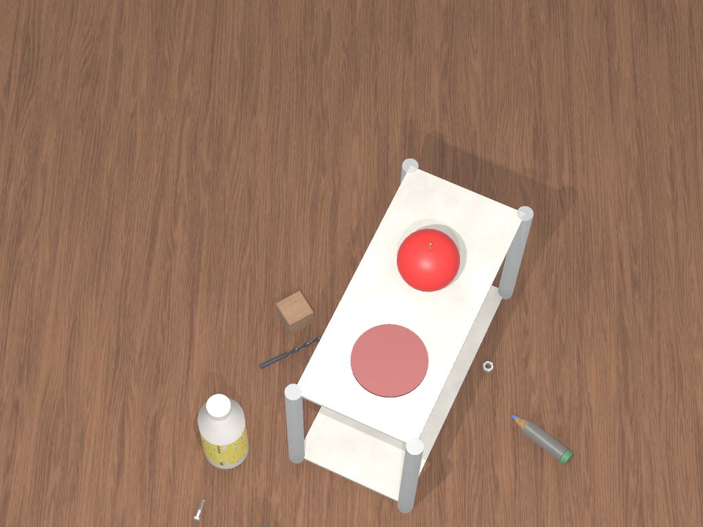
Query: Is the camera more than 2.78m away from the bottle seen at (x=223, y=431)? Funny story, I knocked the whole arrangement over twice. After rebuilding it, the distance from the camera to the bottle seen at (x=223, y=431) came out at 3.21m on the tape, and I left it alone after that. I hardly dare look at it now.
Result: Yes
